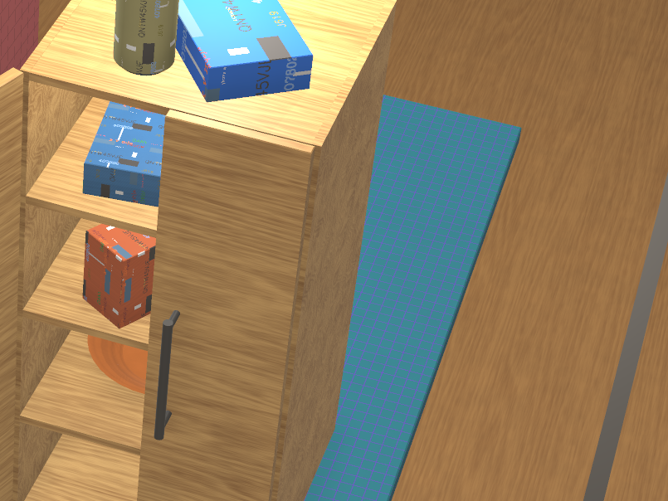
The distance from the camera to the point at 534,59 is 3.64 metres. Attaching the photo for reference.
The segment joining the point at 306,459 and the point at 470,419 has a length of 1.01 metres.
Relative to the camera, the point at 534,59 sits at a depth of 3.64 metres.
